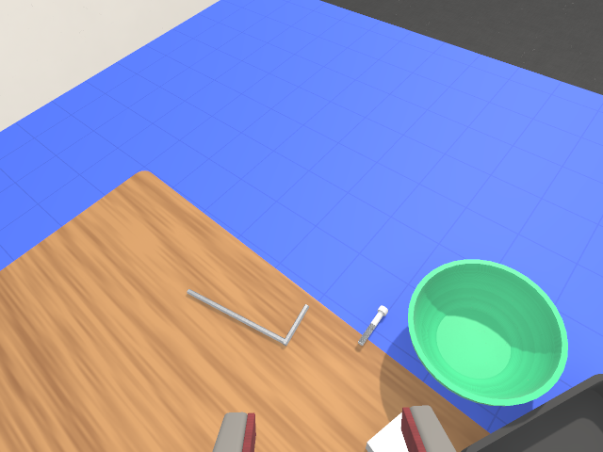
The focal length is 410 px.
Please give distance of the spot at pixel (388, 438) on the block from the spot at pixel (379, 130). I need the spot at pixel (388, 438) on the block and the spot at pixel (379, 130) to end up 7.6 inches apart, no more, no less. 9.9 inches
